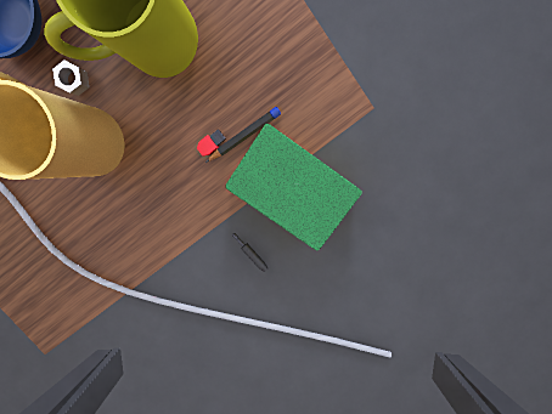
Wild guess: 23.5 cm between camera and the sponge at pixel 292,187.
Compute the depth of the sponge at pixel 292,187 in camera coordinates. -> 28.7 cm.
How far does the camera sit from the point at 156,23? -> 23 cm.
